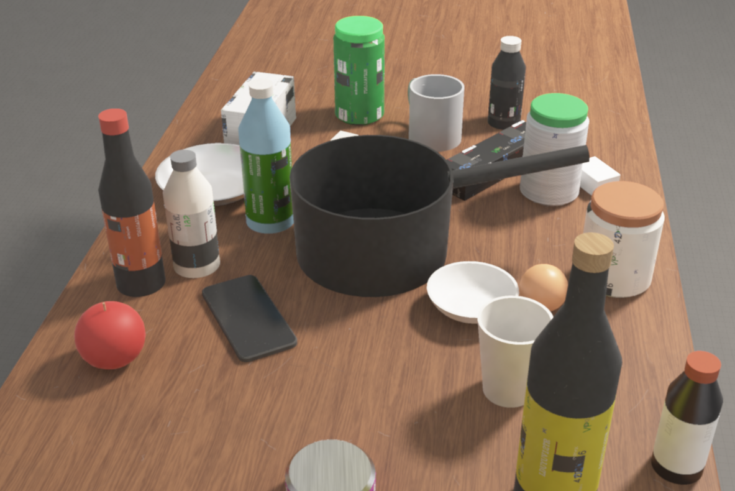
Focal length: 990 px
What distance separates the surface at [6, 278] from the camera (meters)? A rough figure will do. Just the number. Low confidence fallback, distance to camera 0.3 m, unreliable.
2.53

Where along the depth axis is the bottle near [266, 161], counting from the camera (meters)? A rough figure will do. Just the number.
1.24

